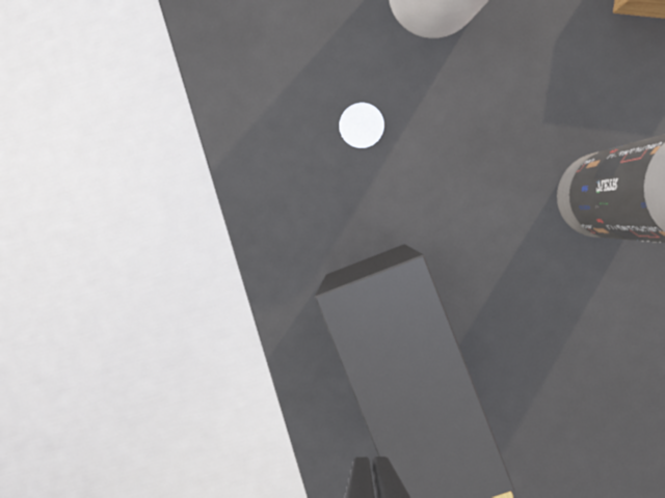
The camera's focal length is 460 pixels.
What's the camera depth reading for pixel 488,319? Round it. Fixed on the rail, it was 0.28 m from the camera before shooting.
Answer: 0.28 m
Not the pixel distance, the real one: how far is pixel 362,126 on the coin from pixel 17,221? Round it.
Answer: 1.03 m
